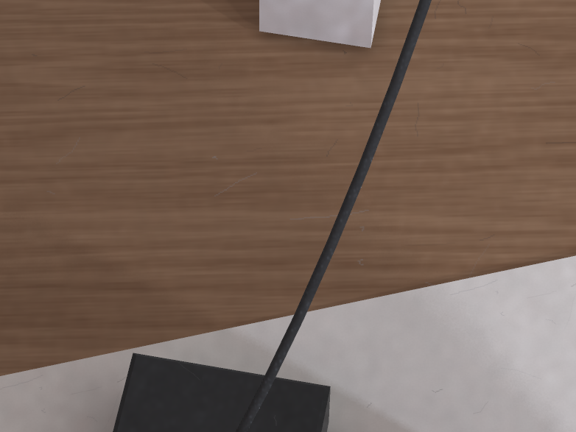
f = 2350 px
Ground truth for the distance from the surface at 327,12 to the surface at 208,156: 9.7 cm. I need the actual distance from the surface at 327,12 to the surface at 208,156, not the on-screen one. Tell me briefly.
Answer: Using the given value, 9.7 cm.
